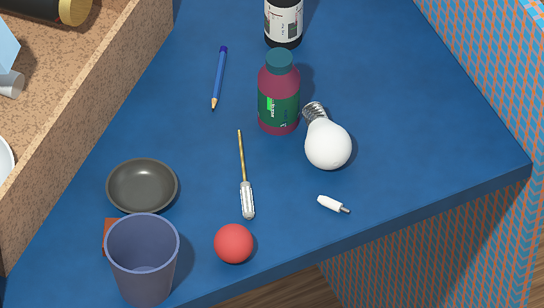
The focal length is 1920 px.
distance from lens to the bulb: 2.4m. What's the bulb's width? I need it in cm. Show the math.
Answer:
Depth ~ 240.0 cm (your figure)
Endpoints: (305, 151), (336, 123)
Apparent size = sqrt((336 - 305)**2 + (151 - 123)**2) = 42 px
True size = depth * apparent size / focal length = 240.0 * 42 / 1920 = 5.2 cm
